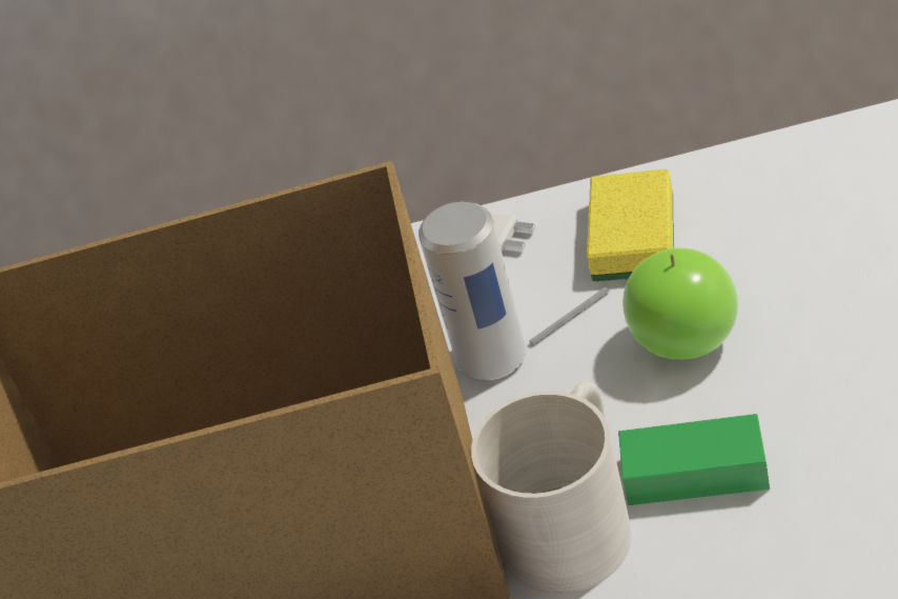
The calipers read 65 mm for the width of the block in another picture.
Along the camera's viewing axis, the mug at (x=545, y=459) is 1070 mm out.
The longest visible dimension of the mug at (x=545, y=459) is 126 mm.
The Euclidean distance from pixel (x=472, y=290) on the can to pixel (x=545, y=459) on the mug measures 129 mm.
